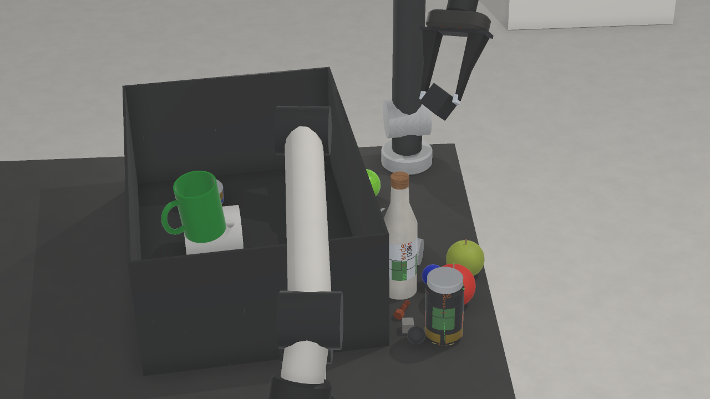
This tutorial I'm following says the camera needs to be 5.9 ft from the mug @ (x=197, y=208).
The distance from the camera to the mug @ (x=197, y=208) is 6.8 ft.
